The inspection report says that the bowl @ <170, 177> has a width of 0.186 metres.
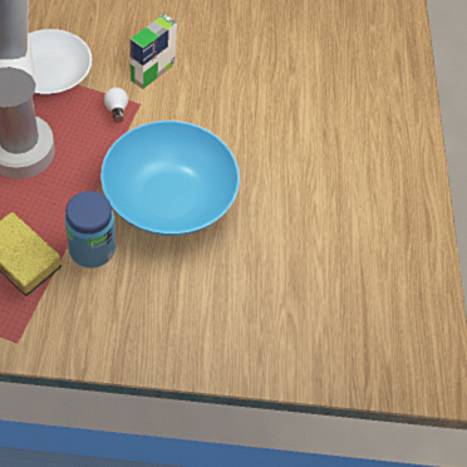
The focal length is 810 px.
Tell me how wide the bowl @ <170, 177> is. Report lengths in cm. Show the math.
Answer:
True size ≈ 18.6 cm (your figure)
Answer: 18.6 cm
